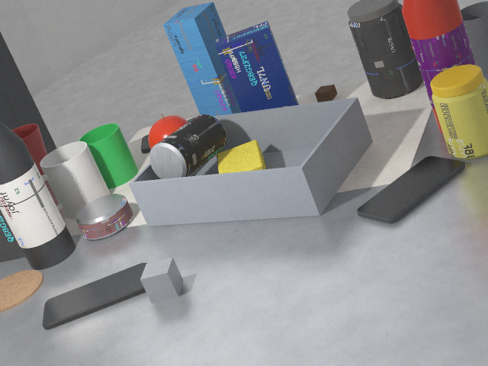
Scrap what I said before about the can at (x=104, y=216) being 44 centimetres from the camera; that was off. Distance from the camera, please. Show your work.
Physical size ≈ 8.5 cm
Edges: (79, 229), (129, 204)
Size in the image = √((129 − 79)² + (229 − 204)²) = 56 px
Focal length ≈ 1060 px
Distance from the camera = focal length × physical size / size in the image = 1060 × 8.5 / 56 = 160.9 cm
